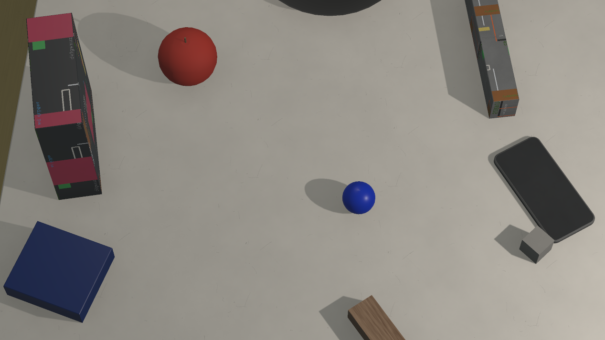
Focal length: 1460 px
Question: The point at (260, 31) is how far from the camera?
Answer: 2.02 metres

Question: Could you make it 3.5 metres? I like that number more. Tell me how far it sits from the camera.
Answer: 2.02 metres

